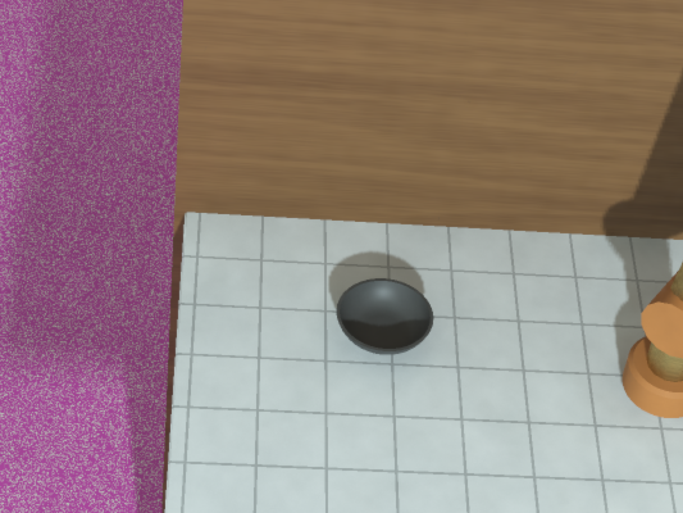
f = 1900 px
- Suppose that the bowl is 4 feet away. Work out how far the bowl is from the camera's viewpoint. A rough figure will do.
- 4 feet
